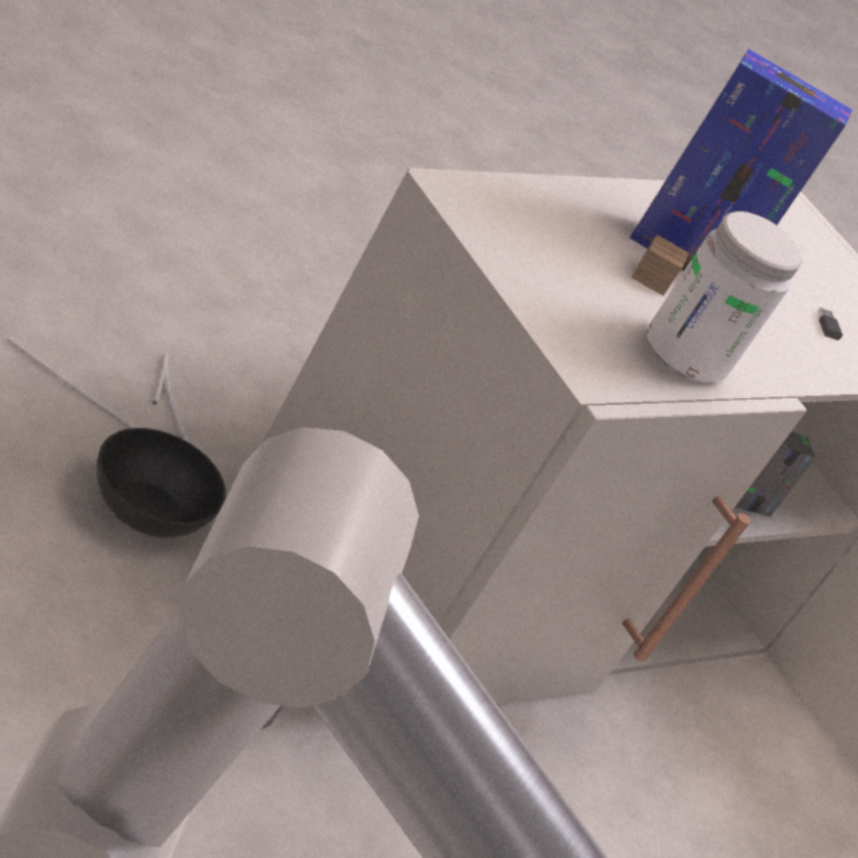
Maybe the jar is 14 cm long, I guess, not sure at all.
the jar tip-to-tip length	13 cm.
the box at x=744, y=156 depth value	155 cm.
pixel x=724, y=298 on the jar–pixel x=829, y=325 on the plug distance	22 cm.
